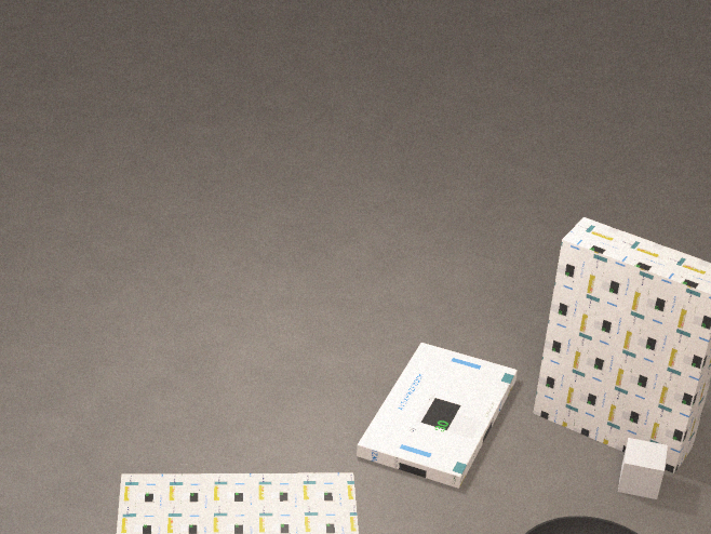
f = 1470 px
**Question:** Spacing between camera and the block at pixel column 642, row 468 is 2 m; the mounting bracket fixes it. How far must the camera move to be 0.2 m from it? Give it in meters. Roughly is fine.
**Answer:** 1.8 m.

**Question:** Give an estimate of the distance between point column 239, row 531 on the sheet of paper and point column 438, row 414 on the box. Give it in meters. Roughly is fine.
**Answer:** 0.4 m.

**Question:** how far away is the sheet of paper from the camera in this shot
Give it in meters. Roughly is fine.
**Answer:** 2 m.

